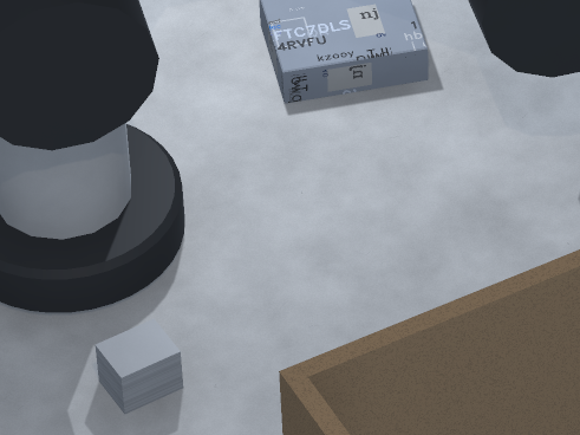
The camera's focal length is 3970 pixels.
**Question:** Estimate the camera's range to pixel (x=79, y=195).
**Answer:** 7.4 feet

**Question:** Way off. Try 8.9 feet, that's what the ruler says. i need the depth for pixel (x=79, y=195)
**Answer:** 8.9 feet

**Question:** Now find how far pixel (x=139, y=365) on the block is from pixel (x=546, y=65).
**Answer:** 1.1 feet

